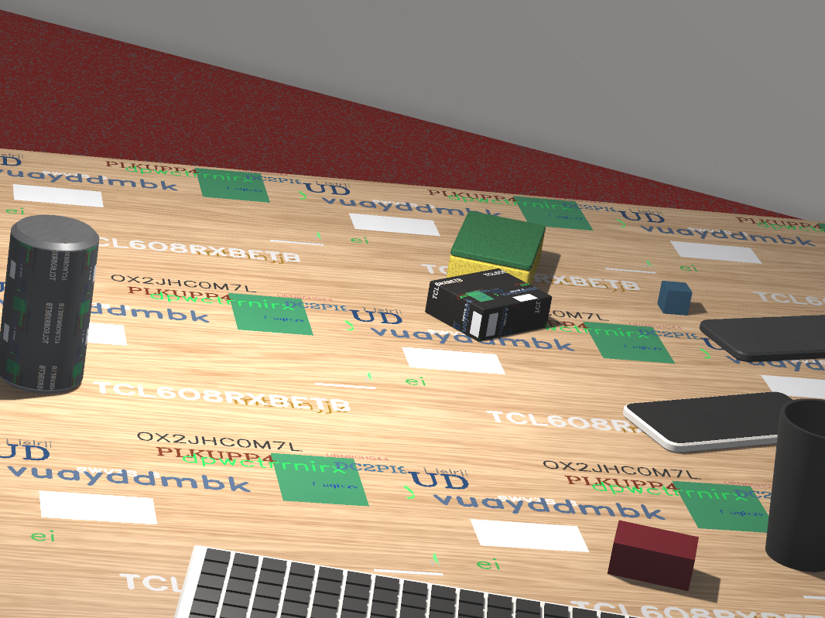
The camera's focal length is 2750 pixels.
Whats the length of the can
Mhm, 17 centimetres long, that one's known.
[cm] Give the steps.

True span = 17.0 cm, as given
No estimate is needed, so the answer is 17.0 cm.
